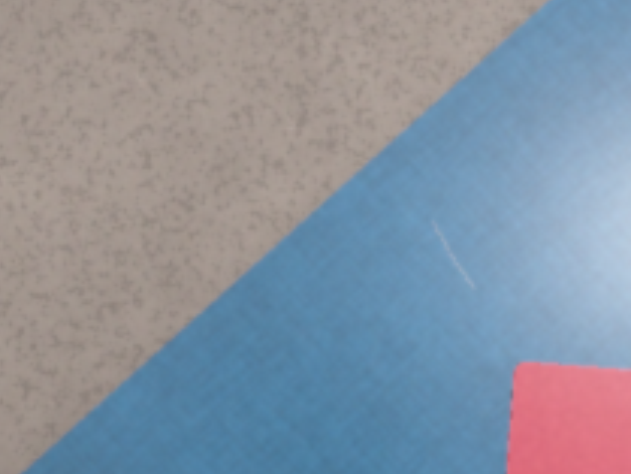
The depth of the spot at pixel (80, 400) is 7.9 inches.
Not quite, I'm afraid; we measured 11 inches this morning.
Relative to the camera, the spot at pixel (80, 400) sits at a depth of 11 inches.
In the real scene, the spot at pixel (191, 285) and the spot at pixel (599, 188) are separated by 6.1 inches, point to point.
